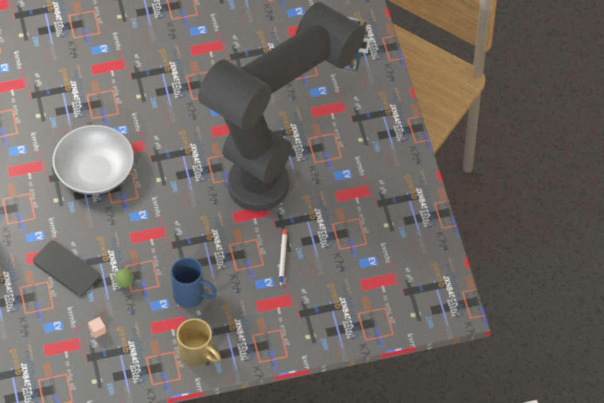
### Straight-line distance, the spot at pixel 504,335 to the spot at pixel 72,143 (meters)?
About 1.43 m

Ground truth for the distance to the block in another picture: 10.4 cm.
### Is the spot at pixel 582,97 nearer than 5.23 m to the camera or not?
No

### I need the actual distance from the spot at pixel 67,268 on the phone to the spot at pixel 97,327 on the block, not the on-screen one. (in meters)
About 0.18 m

